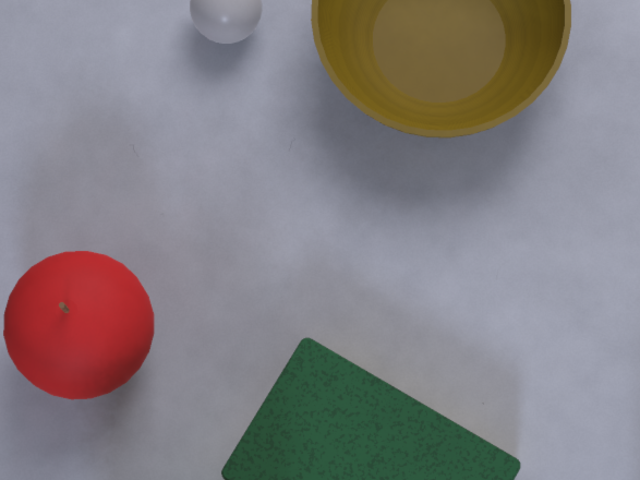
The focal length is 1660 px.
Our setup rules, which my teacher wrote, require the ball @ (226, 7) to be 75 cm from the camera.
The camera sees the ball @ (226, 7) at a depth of 76.2 cm.
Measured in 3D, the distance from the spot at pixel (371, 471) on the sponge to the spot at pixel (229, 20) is 21.6 cm.
